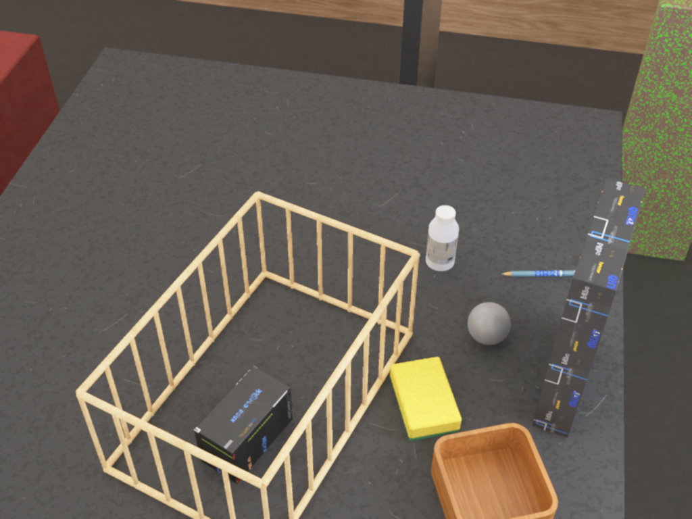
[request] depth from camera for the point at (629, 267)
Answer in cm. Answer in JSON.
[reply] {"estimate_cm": 271.7}
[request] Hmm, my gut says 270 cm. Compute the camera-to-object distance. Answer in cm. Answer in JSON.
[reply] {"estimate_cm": 271.7}
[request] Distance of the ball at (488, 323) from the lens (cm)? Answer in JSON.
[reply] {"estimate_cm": 131.7}
